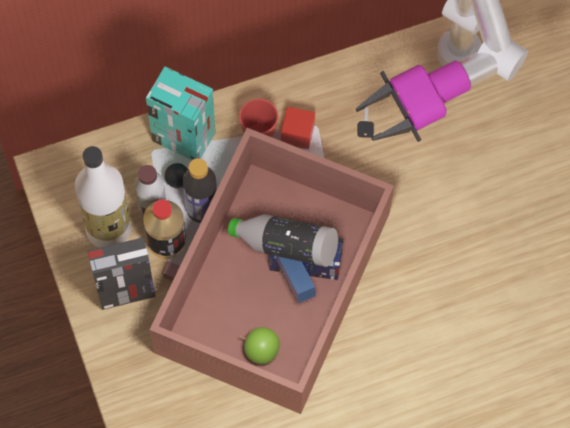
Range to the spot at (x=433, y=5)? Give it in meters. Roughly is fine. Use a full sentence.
Seen from the camera, the spot at (x=433, y=5) lies at a depth of 3.8 m.

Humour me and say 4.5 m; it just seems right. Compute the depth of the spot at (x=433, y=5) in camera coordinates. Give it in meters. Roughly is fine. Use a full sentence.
Along the camera's viewing axis, the spot at (x=433, y=5) is 3.8 m out.

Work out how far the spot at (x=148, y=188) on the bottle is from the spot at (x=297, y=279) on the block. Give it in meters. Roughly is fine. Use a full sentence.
The direct distance between the spot at (x=148, y=188) on the bottle and the spot at (x=297, y=279) on the block works out to 0.3 m.

